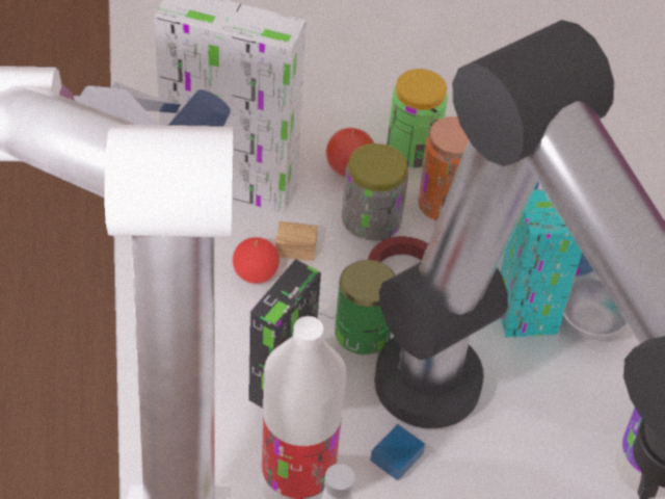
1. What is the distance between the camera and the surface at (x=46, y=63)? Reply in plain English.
I'd estimate 11 feet.
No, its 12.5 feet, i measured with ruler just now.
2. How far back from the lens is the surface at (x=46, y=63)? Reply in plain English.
The answer is 12.5 feet.
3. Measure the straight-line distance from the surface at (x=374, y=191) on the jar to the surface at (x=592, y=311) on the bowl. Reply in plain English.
It comes to 1.2 feet.
